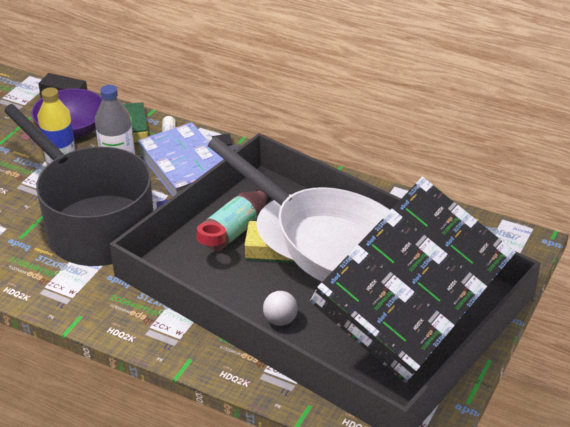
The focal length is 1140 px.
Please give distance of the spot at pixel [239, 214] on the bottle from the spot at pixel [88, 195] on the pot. Somewhere around 0.31 meters.
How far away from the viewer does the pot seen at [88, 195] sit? I'd estimate 2.14 meters.
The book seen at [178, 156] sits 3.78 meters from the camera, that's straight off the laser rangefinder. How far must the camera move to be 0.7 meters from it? That would be 3.08 meters.
